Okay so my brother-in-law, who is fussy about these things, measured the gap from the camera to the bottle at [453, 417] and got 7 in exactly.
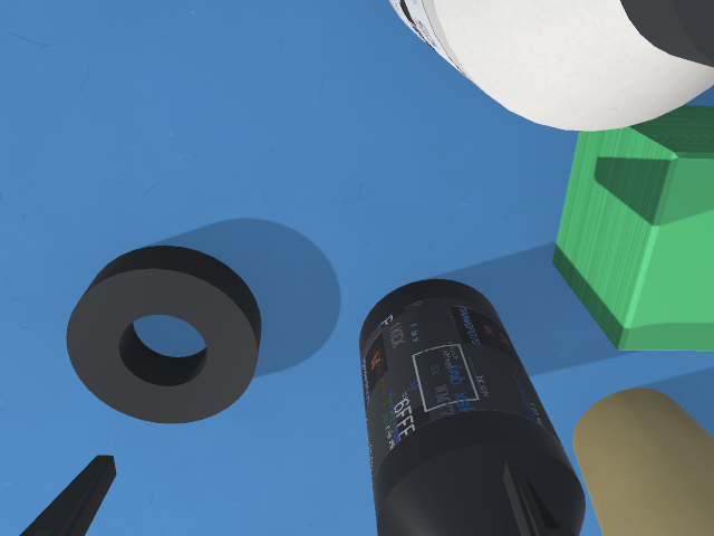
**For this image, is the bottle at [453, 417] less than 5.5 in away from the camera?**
No.

